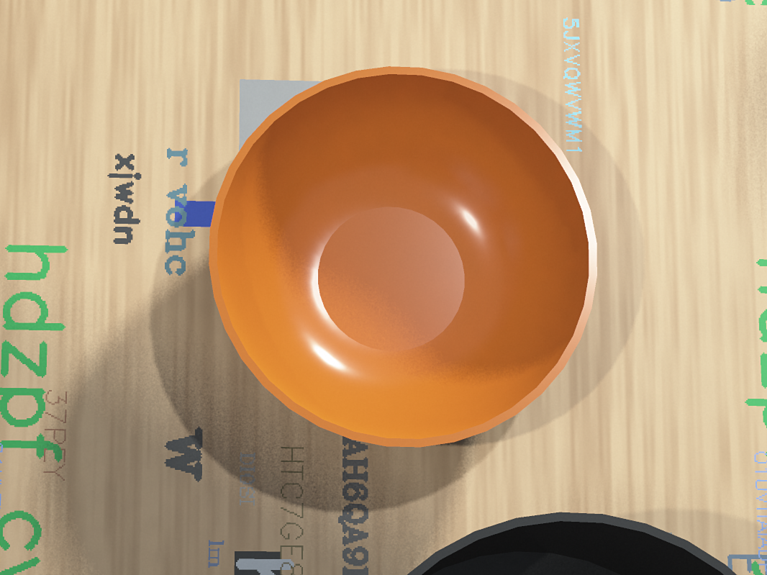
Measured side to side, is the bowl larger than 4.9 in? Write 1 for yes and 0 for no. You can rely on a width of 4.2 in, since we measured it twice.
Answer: 0
